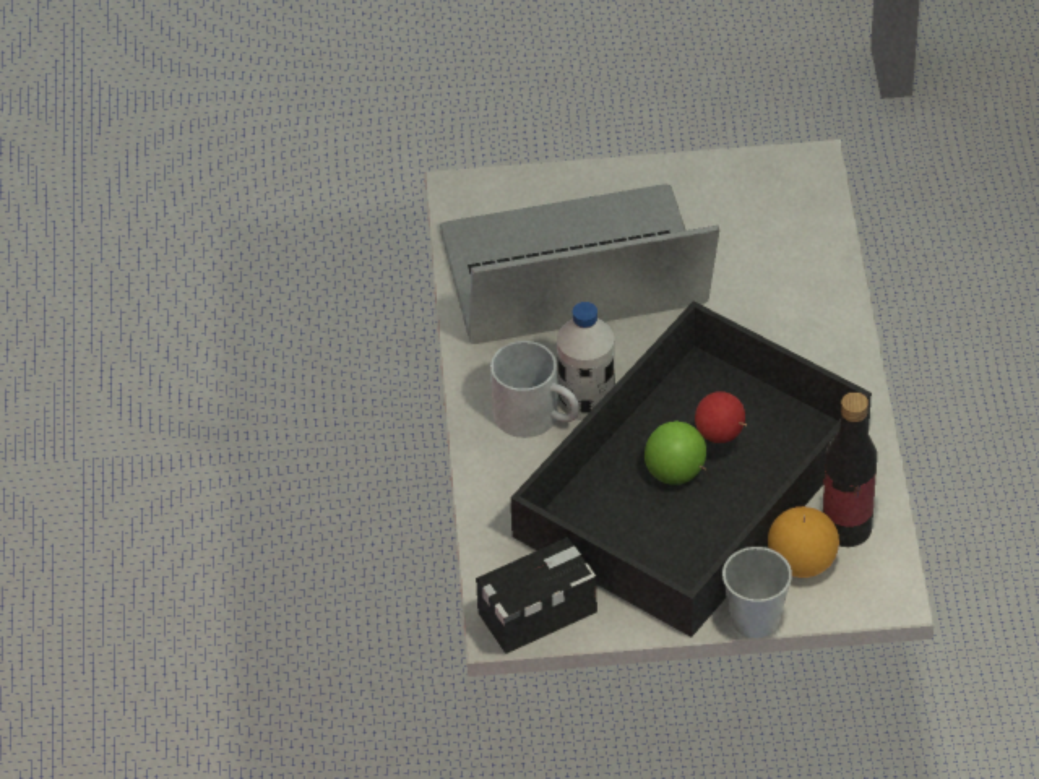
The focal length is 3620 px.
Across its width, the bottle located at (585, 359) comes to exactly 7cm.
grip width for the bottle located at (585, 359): 7cm.
